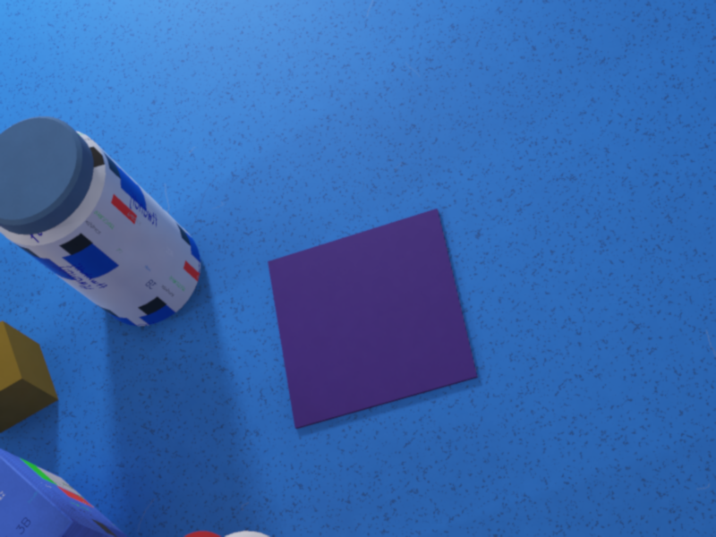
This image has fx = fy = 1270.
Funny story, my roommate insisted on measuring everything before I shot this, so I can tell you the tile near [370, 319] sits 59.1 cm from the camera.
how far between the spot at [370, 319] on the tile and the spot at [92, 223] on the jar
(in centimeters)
The 3D distance between the spot at [370, 319] on the tile and the spot at [92, 223] on the jar comes to 13.6 cm.
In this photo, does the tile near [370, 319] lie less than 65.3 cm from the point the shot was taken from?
Yes.
